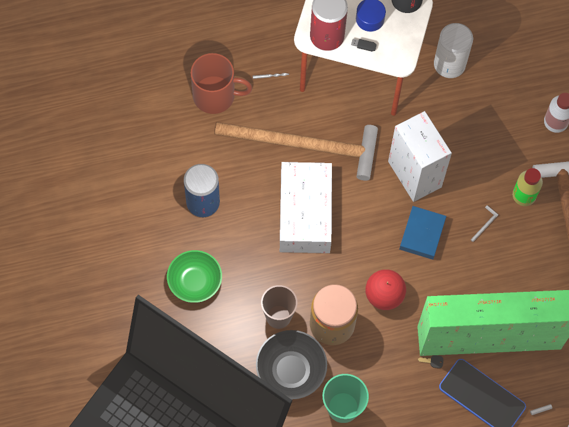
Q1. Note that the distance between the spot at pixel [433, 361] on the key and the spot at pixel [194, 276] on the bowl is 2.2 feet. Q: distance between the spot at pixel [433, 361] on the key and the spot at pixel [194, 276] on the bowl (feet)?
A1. 2.2 feet

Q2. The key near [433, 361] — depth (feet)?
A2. Approx. 13.4 feet

